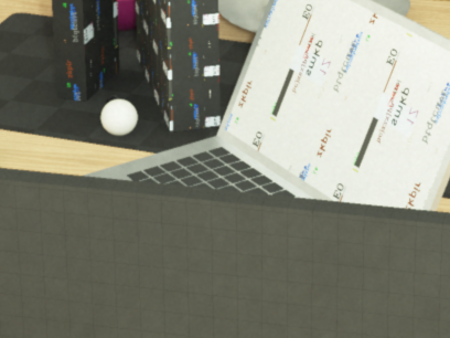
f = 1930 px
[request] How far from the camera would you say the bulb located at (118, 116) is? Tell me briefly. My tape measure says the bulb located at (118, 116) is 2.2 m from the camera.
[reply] It's 2.2 m away.
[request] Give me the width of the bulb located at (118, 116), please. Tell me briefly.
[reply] 0.04 m wide.
